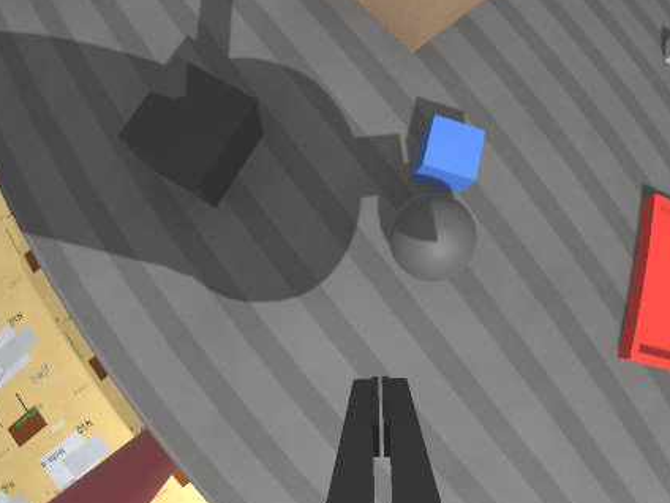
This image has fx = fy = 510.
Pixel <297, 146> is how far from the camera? 247 mm
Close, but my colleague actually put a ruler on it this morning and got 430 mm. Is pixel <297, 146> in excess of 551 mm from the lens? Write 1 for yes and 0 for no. 0
